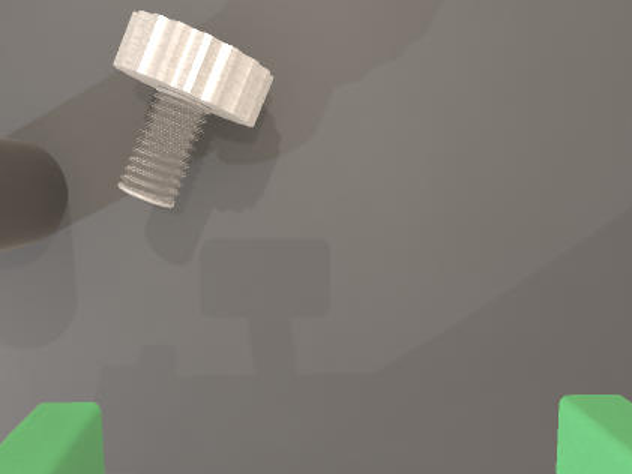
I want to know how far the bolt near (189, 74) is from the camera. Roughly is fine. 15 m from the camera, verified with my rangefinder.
Roughly 15 centimetres. The 15 m figure must have the wrong number or unit.

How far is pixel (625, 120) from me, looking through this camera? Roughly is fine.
20 centimetres.

